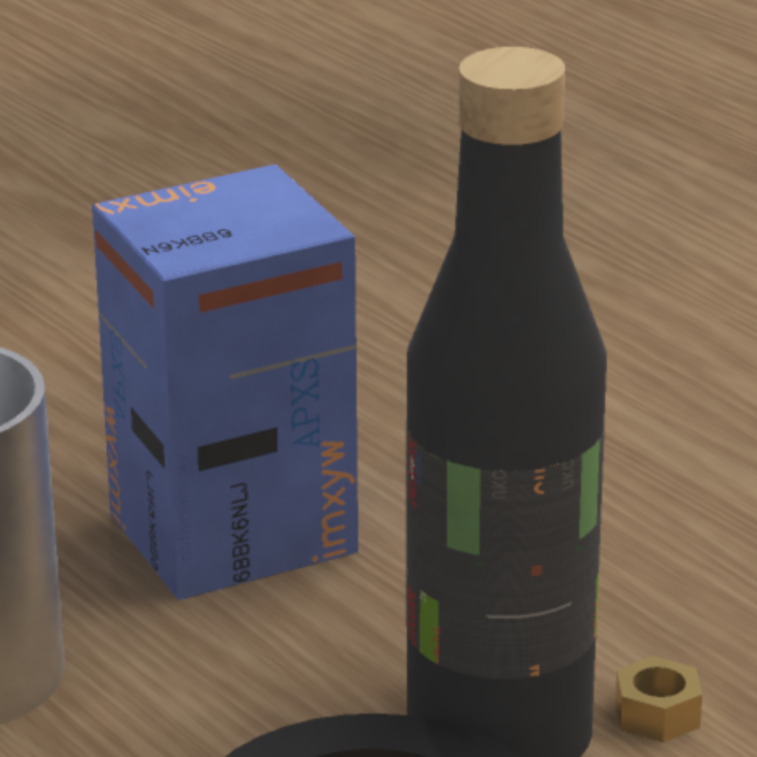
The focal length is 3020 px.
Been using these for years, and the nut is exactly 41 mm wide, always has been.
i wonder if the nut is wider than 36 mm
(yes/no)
yes
